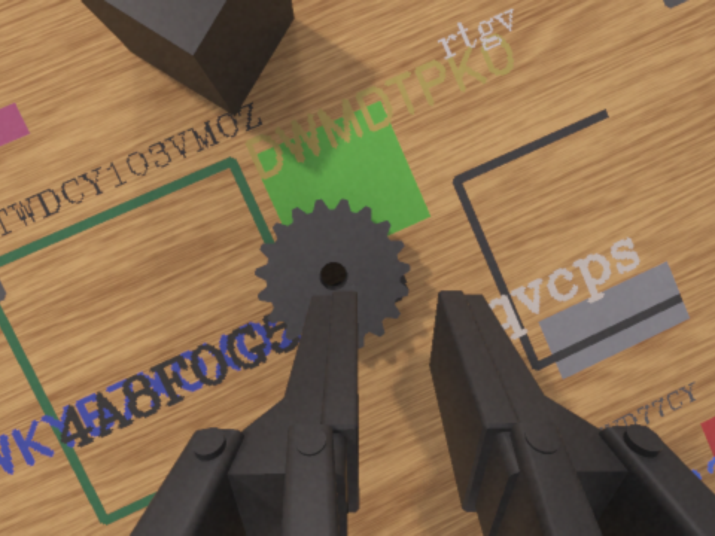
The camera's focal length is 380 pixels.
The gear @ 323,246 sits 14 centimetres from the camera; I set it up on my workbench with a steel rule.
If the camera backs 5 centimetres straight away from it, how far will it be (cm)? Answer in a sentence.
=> Going by the figure you gave, it's 19 centimetres.
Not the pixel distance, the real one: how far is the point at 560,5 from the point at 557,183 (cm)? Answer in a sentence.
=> I get 7.7 centimetres.
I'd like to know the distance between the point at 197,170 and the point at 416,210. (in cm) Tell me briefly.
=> Straight line: 9.3 centimetres.
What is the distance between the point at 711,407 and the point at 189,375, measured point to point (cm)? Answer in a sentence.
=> I get 23.5 centimetres.
